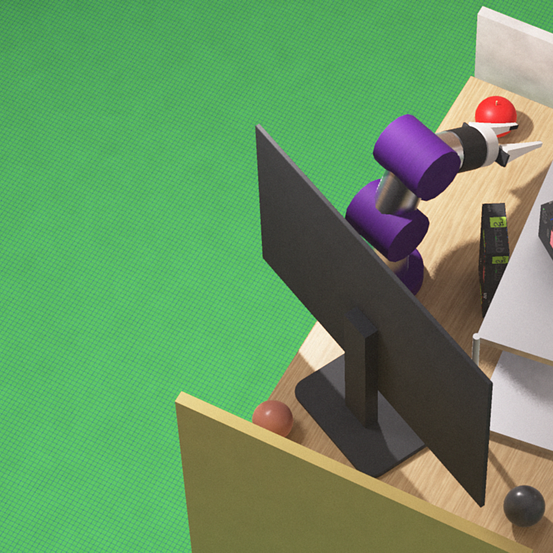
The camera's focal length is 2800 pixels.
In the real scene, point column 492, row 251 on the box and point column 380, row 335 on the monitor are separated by 29 cm, point to point.
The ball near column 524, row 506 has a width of 6 cm.
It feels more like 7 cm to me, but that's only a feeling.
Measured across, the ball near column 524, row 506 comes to 6 cm.
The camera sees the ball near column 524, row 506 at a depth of 438 cm.
